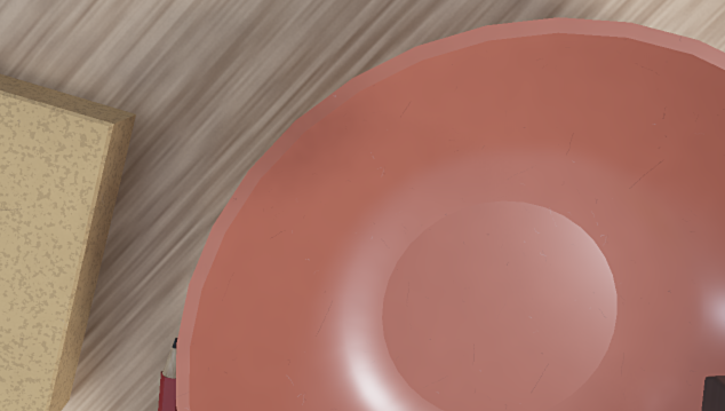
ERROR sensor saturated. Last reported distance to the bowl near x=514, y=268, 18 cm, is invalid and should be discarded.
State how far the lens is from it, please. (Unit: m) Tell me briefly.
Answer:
Somewhere near 0.212m.
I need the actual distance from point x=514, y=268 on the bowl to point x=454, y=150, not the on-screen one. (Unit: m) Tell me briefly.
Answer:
About 0.041m, straight-line.
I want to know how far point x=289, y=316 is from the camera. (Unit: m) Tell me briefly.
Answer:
Somewhere near 0.2m.
